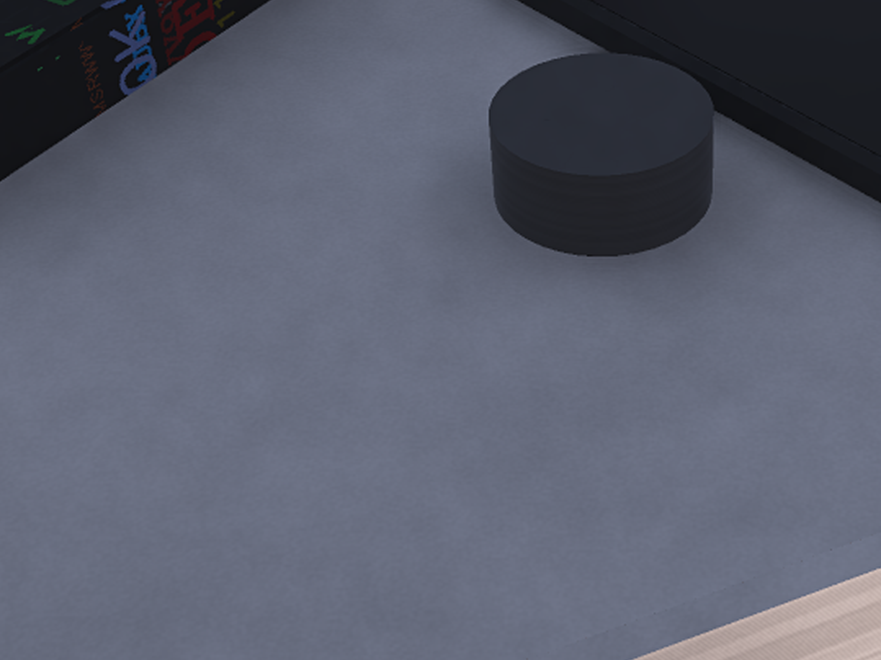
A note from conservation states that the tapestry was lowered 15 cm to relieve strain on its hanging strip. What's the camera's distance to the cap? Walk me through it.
Real size ~ 3.3 cm
Endpoints: (491, 154), (711, 154)
Apparent size = 711 - 491 = 220 px
Focal length ~ 1800 px
Distance = focal length * real size / apparent size = 1800 * 3.3 / 220 = 27.0 cm
